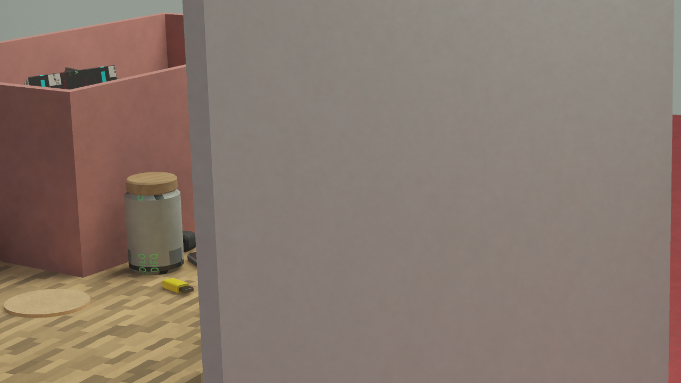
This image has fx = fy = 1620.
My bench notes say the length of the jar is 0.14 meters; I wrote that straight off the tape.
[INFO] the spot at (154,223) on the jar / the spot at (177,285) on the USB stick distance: 0.11 meters
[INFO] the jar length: 0.14 meters
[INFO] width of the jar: 0.08 meters
